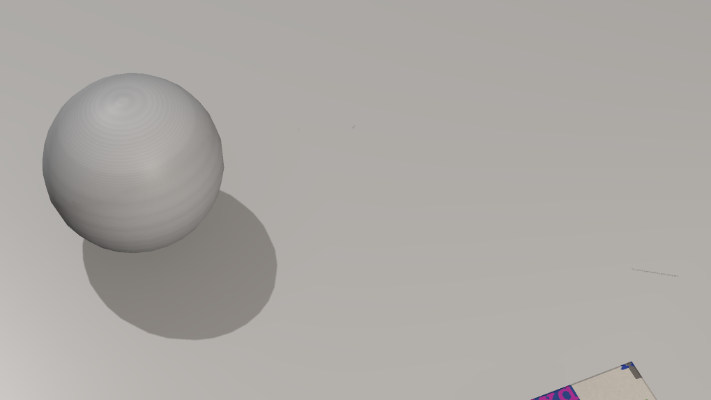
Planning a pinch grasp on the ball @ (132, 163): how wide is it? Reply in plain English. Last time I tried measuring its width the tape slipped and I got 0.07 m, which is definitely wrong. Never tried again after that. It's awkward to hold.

Around 0.055 m, I'd say.

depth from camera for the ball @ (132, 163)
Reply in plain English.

0.411 m, roughly.

